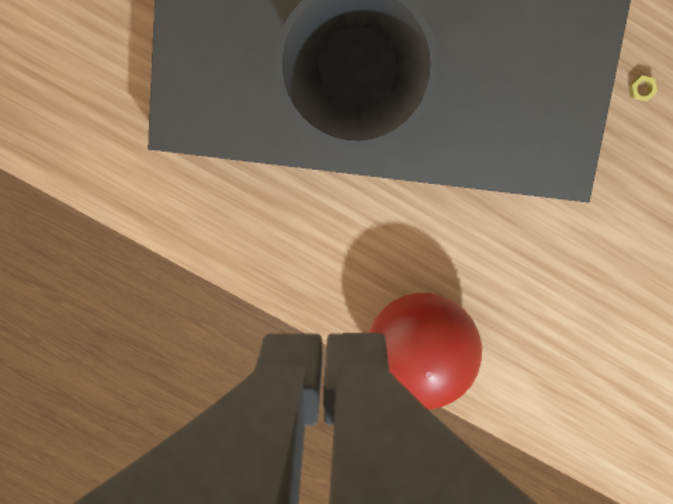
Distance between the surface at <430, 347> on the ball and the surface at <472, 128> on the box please approx. 11.8cm
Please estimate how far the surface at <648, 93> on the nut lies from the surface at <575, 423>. approx. 20.9cm
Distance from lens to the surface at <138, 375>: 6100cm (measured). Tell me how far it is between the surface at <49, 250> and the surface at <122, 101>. approx. 88.1cm
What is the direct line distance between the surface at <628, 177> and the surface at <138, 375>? approx. 103.2cm
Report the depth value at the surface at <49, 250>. approx. 120.9cm
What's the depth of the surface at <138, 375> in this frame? I think there's been a mix-up: it looks like 126.1cm, not 6100cm.
